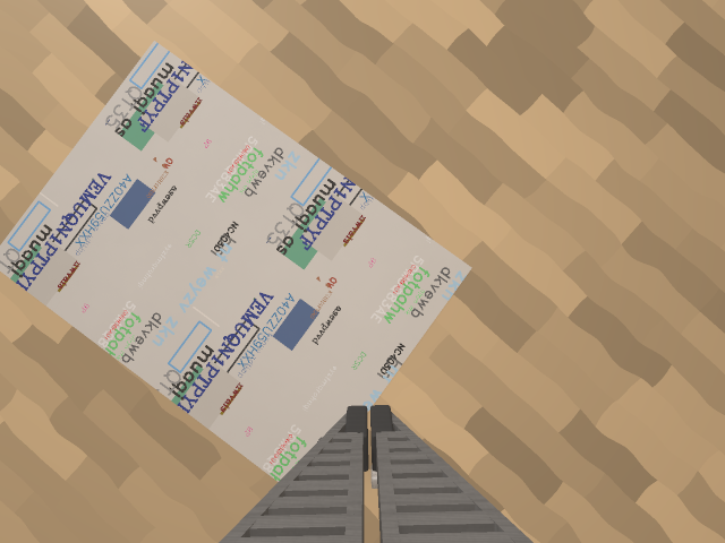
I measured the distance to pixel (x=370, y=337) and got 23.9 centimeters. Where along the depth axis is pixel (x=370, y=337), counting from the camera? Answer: 23.9 centimeters
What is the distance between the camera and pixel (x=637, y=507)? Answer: 23.2 centimeters
